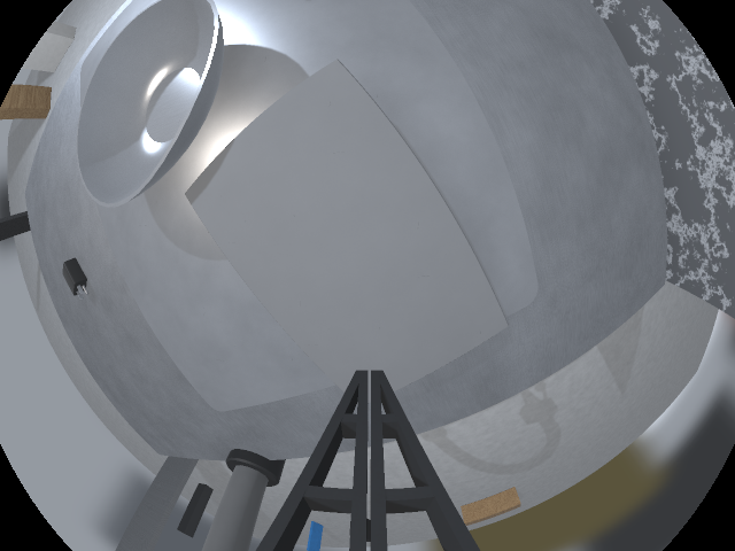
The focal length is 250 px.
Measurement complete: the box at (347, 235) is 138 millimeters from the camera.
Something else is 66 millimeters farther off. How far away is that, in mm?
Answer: That would be 204 millimeters.
